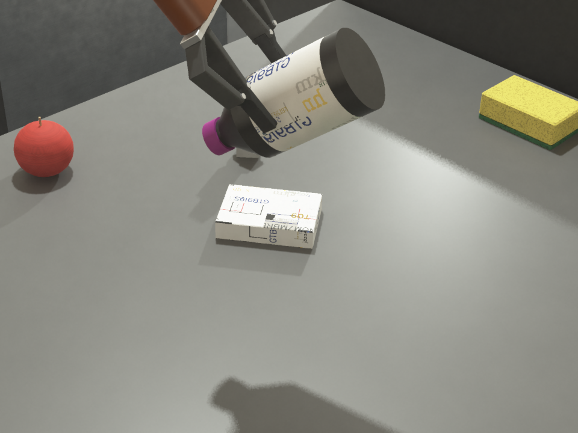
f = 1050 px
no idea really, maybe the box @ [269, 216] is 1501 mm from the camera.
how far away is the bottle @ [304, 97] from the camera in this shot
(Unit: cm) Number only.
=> 80.7
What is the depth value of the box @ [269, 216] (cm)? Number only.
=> 109.1
